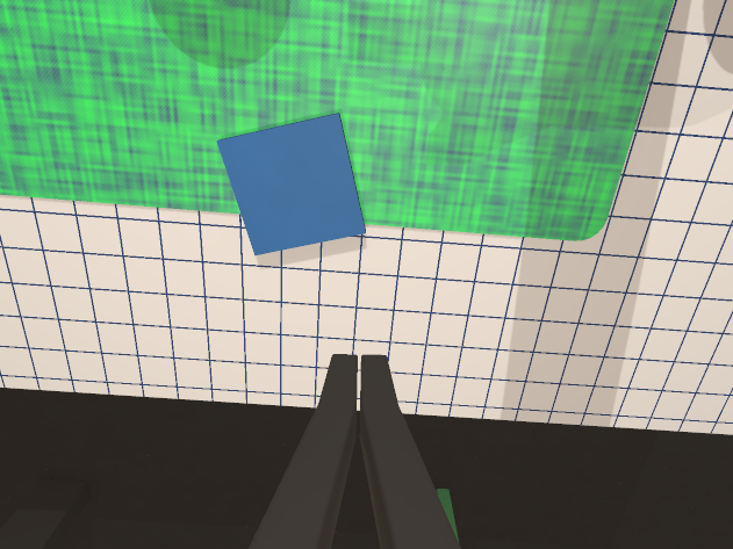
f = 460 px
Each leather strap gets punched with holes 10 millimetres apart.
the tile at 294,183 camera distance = 282 millimetres
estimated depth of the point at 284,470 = 1350 millimetres
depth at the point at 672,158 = 284 millimetres
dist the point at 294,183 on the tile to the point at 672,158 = 235 millimetres
